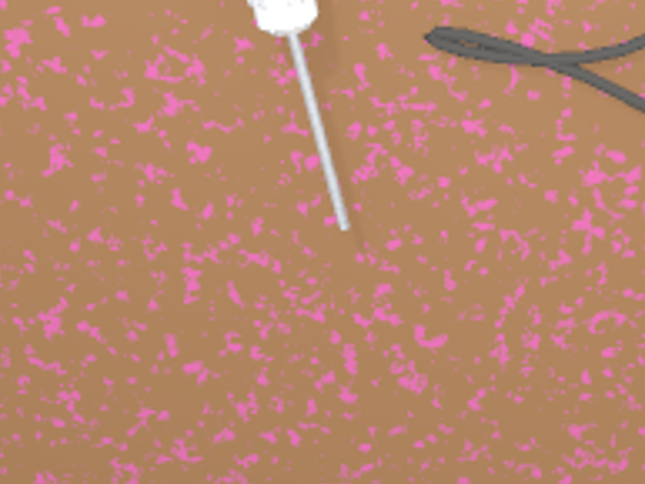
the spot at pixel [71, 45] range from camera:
45 centimeters
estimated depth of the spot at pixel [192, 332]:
50.1 centimeters
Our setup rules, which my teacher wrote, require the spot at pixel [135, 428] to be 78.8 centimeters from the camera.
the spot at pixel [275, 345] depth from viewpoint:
49.9 centimeters
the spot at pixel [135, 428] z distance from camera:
52.7 centimeters
